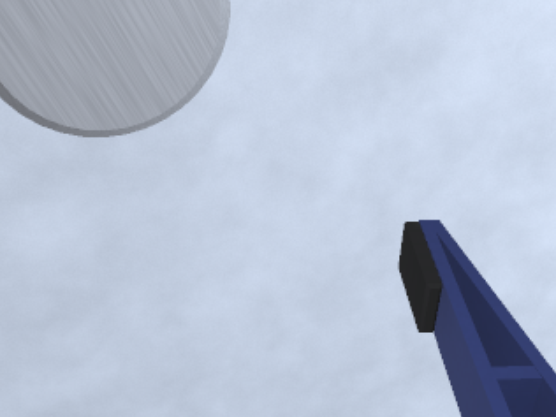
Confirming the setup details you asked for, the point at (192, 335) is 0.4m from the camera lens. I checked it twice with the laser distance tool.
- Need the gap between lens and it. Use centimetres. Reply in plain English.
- The camera is separated from the point at (192, 335) by 40 cm.
